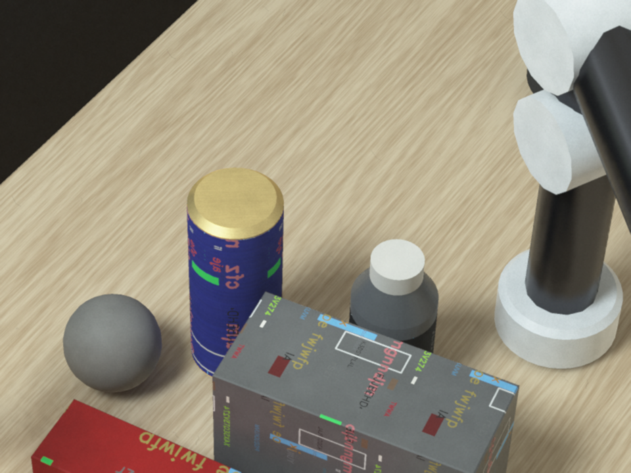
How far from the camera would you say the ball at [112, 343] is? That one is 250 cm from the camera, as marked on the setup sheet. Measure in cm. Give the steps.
Distance from the camera ≈ 250.0 cm (from the question)
Answer: 250.0 cm
